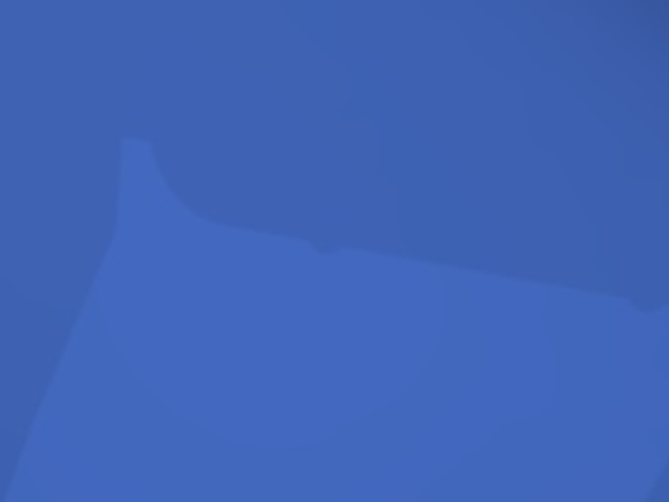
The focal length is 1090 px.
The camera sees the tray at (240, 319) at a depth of 12.8 cm.
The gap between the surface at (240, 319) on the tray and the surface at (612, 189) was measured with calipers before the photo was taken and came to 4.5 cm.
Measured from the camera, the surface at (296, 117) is 12.7 cm away.
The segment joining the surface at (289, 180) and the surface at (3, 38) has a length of 3.9 cm.
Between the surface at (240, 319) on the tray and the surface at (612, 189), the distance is 4.5 cm.
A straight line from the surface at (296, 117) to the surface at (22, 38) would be 3.5 cm long.
